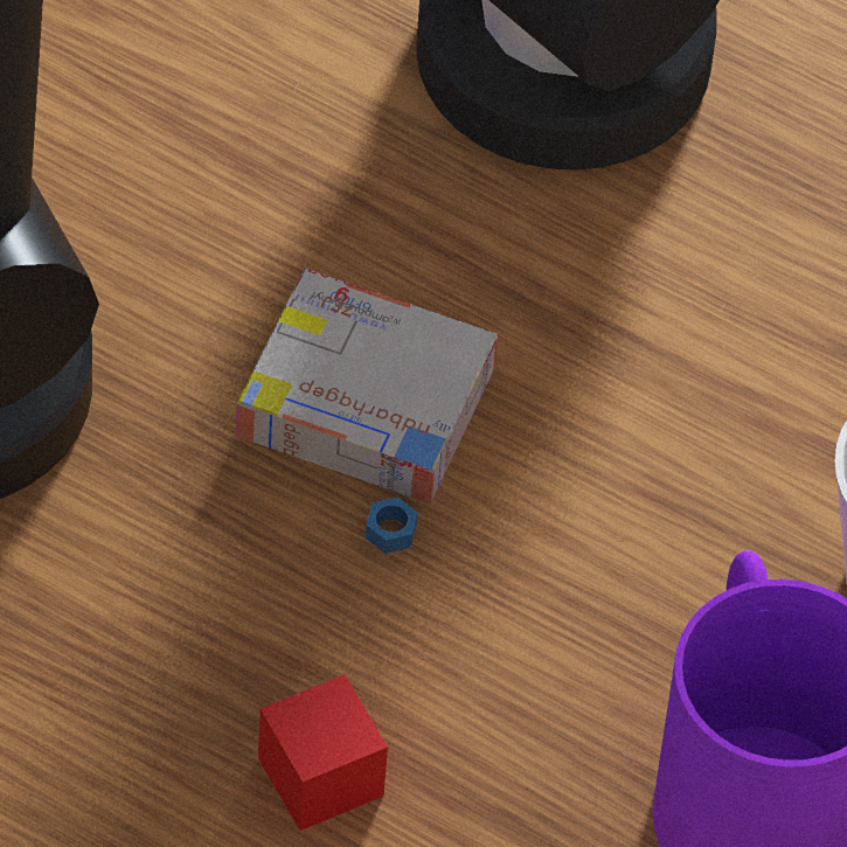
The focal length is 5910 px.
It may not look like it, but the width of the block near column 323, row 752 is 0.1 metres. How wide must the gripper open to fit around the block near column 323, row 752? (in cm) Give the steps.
Real size ≈ 10.0 cm (given)
No estimate is needed, so the answer is 10.0 cm.
